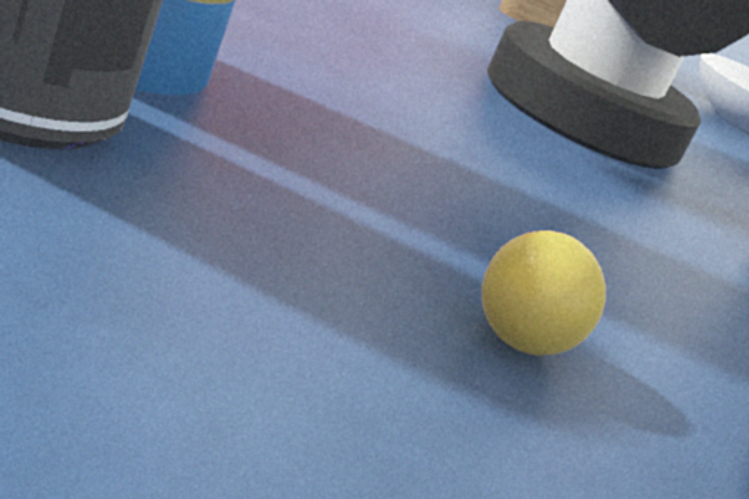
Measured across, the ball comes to 4.2cm.
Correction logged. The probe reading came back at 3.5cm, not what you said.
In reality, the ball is 3.5cm wide.
